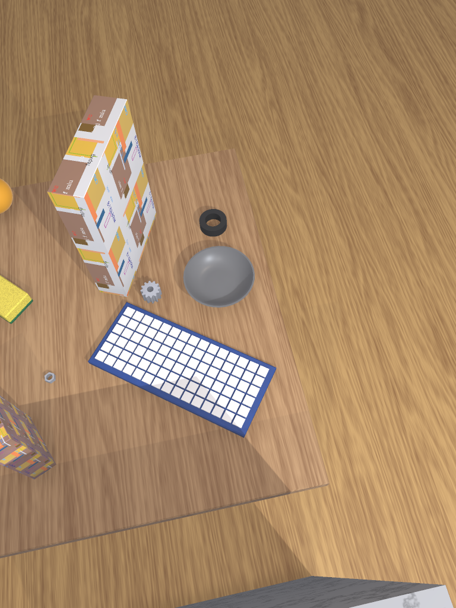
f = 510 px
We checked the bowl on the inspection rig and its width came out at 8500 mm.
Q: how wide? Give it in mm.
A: That 8500 mm doesn't fit this picture. I'd estimate 131 mm.
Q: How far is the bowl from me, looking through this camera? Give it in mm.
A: about 970 mm
